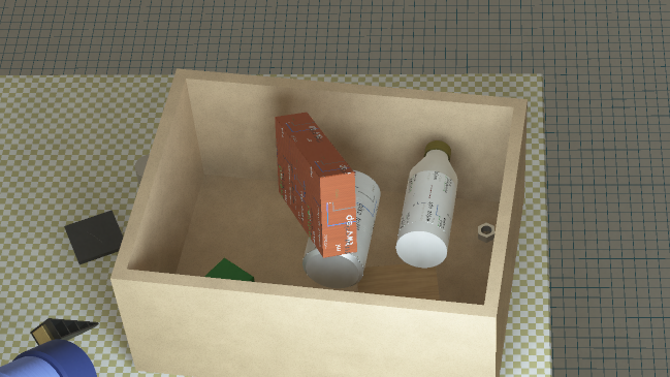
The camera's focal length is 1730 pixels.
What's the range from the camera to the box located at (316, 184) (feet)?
5.8
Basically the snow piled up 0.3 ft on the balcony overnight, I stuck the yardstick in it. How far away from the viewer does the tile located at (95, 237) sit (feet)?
6.7
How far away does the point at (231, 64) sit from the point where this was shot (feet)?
10.1
